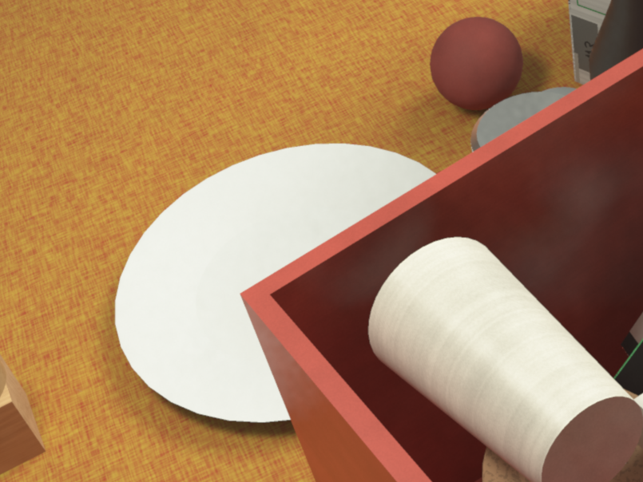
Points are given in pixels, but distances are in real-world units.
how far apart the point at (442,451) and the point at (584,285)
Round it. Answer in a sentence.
It comes to 4 in.
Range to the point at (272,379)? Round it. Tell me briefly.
28 in, roughly.
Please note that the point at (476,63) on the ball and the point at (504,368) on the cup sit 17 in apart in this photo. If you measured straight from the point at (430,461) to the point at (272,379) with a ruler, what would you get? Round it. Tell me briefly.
Straight line: 6 in.
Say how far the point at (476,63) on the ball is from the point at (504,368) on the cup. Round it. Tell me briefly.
17 in
